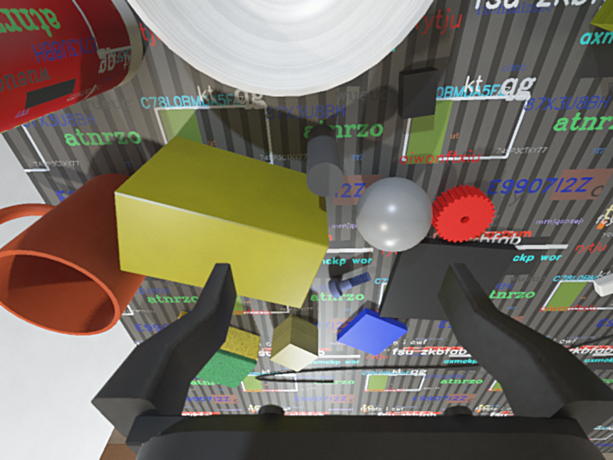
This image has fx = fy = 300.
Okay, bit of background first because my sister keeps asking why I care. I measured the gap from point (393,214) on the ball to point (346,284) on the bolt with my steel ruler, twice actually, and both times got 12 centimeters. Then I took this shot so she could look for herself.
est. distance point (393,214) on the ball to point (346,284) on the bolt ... 12 centimeters
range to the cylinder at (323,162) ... 17 centimeters
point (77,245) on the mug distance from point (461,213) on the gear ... 28 centimeters
